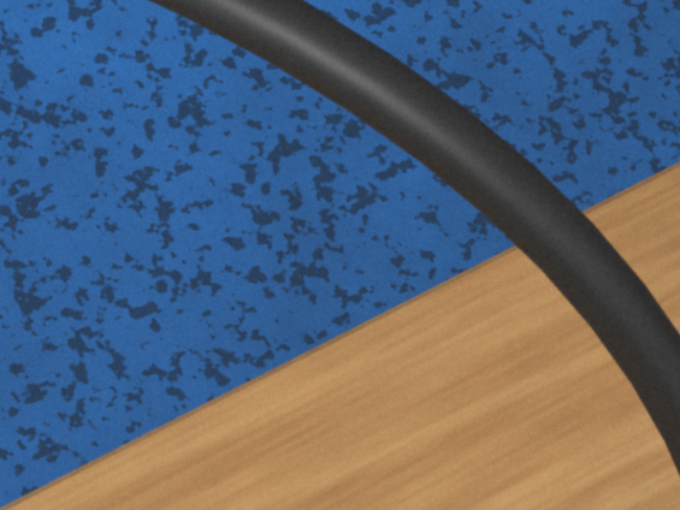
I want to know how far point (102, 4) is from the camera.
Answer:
Approximately 69.6 inches
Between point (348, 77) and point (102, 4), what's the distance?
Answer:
Approximately 44.8 inches
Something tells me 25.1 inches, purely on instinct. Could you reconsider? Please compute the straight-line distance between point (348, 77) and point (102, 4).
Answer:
Approximately 44.8 inches
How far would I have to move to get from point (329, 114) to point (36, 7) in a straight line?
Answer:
Approximately 5.4 inches
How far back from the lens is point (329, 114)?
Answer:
Approximately 69.1 inches
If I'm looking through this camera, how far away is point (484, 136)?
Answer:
Approximately 25.3 inches
